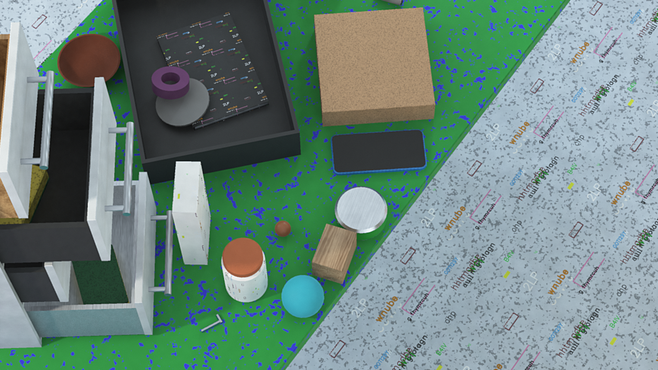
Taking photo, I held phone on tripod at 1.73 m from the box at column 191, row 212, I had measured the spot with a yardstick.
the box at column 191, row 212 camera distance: 1.73 m
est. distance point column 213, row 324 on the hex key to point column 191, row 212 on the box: 0.17 m
